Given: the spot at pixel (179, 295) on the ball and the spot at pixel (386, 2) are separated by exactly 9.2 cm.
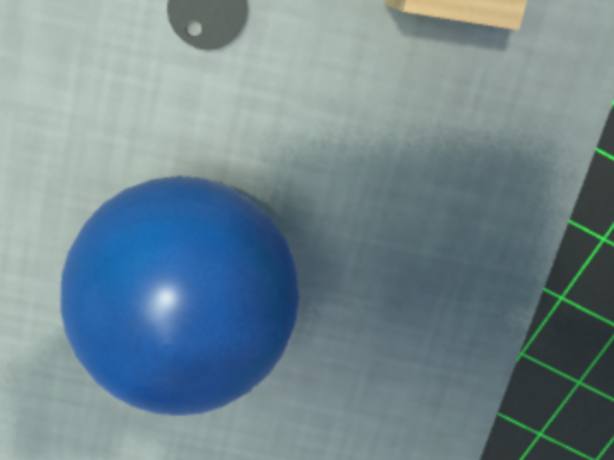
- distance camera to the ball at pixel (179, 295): 16.4 cm
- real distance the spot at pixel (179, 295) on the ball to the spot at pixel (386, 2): 9.2 cm
